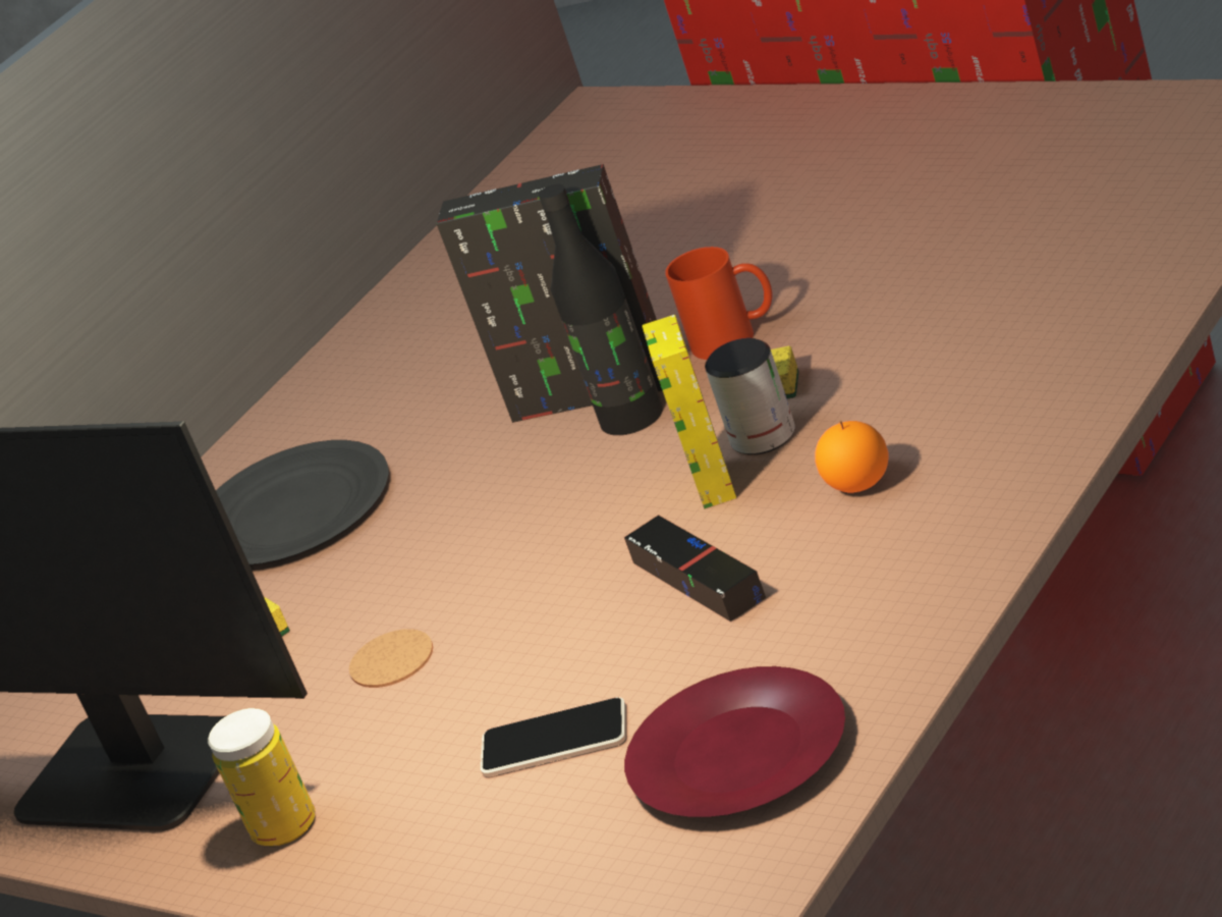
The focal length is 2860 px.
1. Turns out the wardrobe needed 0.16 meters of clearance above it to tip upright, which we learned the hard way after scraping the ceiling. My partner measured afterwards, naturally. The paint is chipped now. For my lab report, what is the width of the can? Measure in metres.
Approx. 0.07 meters
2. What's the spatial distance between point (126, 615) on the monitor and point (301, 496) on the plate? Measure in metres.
Approx. 0.55 meters
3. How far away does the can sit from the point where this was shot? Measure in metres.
Approx. 3.08 meters
